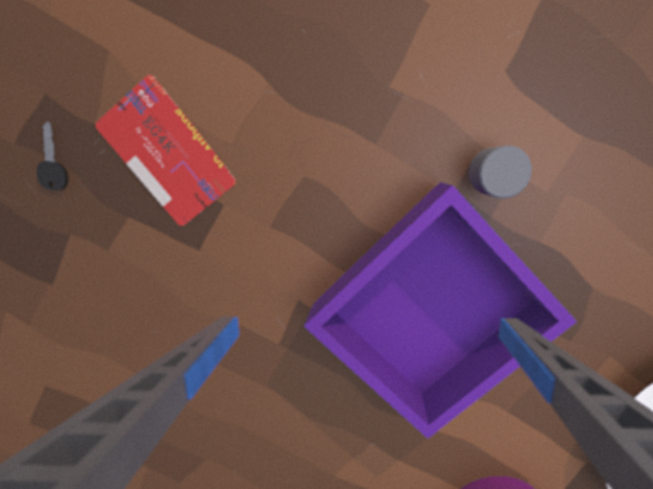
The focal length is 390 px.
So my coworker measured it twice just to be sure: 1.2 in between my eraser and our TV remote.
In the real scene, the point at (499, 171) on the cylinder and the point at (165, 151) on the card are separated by 8.7 in, point to point.
